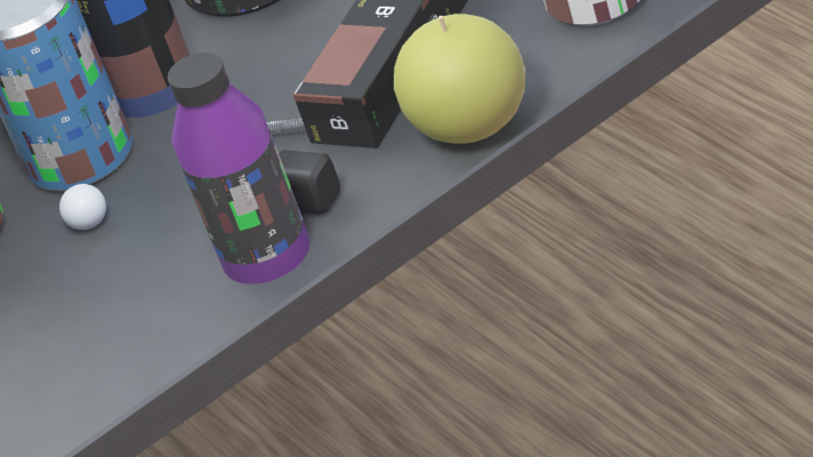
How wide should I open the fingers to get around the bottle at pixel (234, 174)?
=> 0.05 meters.
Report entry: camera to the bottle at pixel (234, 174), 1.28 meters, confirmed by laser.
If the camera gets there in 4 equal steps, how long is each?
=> 0.32 meters.
